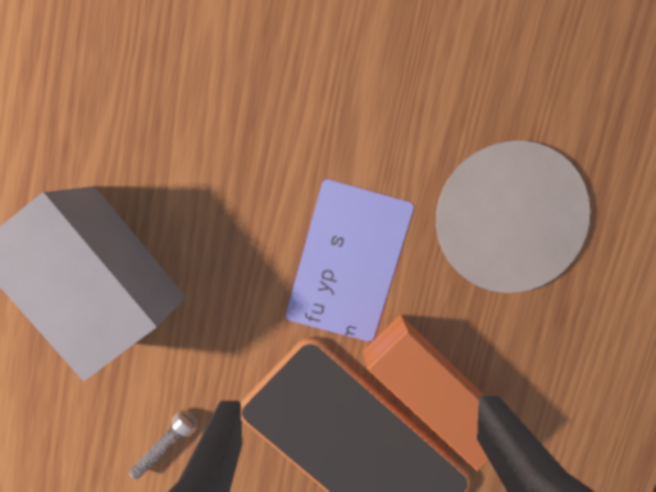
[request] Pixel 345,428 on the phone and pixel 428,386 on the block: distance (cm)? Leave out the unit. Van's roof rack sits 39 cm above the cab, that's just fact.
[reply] 6.1
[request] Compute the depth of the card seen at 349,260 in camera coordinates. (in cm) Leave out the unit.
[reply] 29.8
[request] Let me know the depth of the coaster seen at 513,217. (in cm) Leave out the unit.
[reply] 29
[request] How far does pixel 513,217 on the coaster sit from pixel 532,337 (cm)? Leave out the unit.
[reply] 7.5
